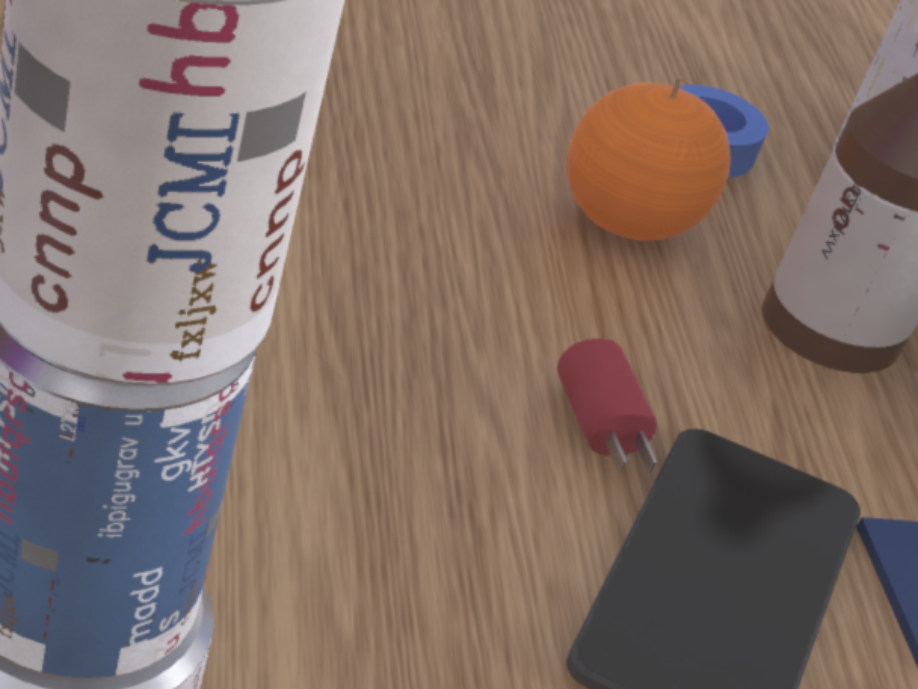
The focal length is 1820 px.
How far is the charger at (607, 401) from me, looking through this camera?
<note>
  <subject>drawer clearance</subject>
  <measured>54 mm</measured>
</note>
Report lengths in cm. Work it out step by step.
Actual span ≈ 5.1 cm
Edges: (582, 342), (631, 452)
Apparent span = sqrt((631 - 582)^2 + (452 - 342)^2) = 120 px
Depth = focal length * actual span / apparent span = 1820 * 5.1 / 120 = 77.3 cm
